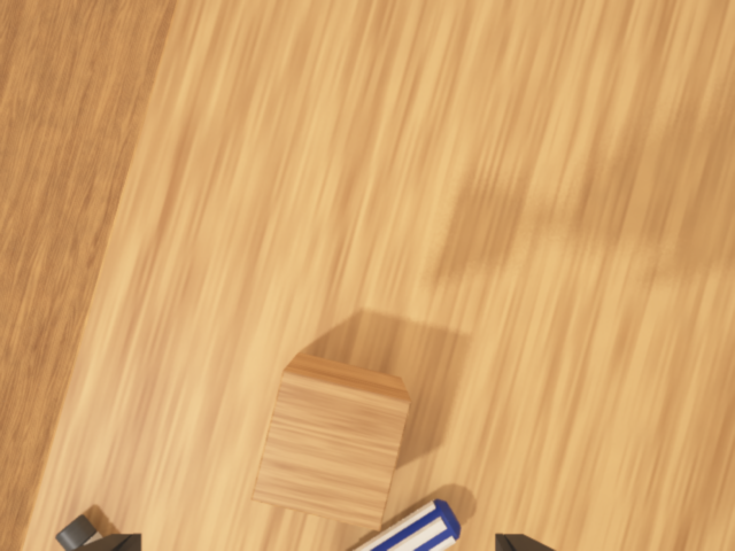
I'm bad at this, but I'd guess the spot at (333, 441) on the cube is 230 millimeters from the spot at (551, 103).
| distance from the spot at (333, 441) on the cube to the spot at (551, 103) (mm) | 190 |
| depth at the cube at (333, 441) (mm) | 198 |
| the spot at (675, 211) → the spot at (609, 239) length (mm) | 36 |
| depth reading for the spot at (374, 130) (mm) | 251 |
